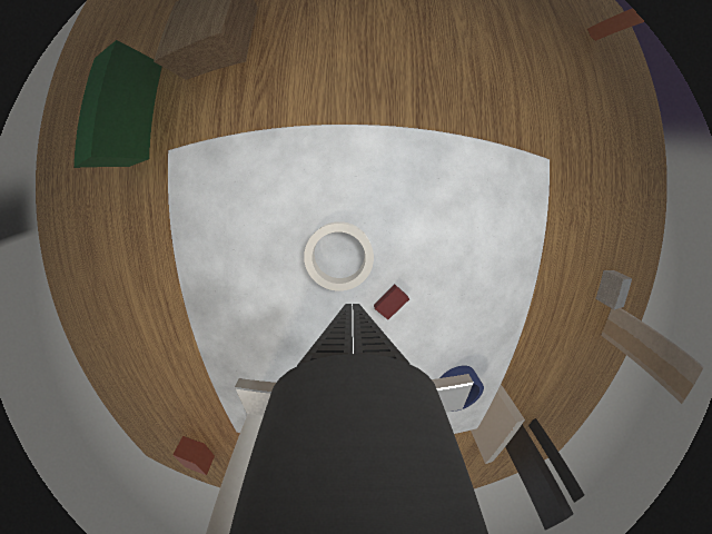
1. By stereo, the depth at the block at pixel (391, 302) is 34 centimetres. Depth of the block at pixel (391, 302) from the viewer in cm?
34 centimetres
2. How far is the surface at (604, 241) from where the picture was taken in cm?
115.8 centimetres
